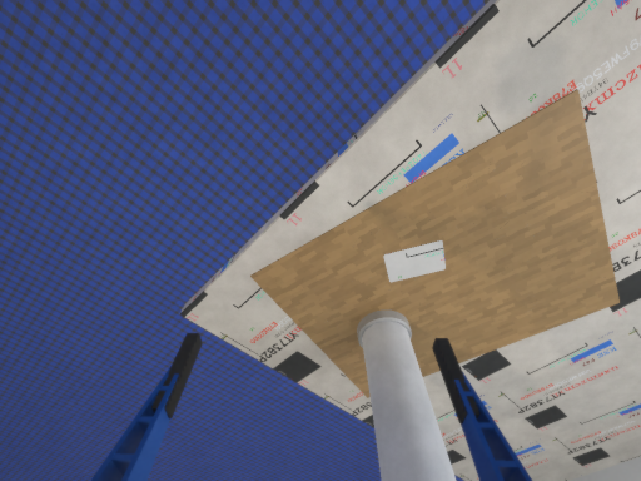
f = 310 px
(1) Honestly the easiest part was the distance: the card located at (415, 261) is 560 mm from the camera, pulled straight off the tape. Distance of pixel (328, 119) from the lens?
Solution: About 1448 mm
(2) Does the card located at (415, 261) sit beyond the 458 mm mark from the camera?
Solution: Yes
